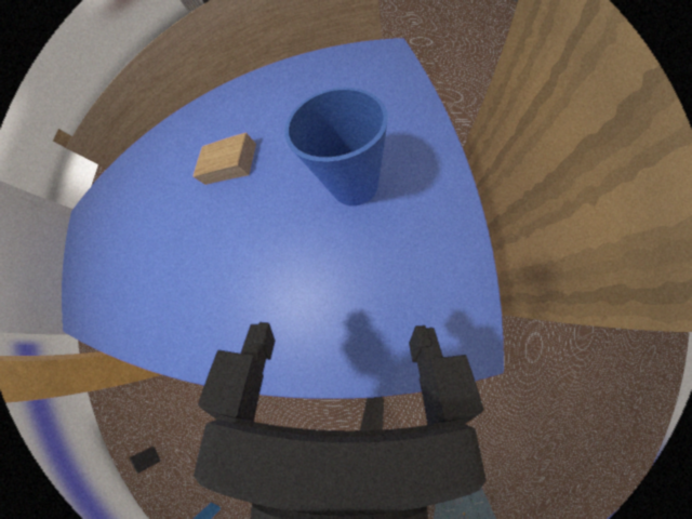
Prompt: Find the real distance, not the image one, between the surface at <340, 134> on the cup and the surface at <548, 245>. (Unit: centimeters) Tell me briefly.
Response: Around 42.3 centimeters.

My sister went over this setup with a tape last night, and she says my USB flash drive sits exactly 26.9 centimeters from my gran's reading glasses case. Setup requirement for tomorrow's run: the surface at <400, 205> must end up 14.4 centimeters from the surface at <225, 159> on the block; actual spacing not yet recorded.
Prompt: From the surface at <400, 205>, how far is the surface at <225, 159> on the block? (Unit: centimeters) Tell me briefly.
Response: ~20.9 centimeters

